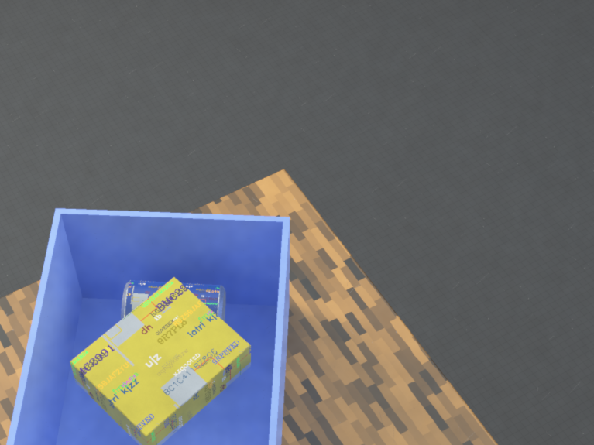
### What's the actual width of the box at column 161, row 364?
148 mm

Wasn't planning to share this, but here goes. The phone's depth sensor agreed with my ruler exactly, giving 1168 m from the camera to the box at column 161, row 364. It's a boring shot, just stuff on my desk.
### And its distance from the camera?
That 1168 m doesn't fit this picture. I'd estimate 1168 mm.

